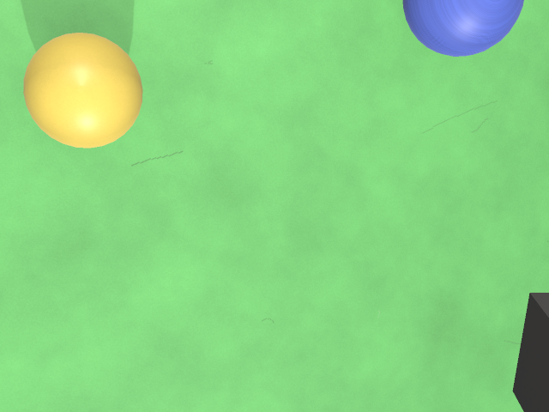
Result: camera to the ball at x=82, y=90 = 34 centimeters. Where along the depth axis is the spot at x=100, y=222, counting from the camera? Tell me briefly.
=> 41.8 centimeters from the camera.
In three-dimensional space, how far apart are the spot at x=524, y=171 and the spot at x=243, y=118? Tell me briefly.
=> It comes to 23.4 centimeters.
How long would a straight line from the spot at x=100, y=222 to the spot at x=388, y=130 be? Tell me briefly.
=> Straight line: 21.7 centimeters.
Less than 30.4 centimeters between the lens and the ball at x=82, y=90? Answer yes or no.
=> no
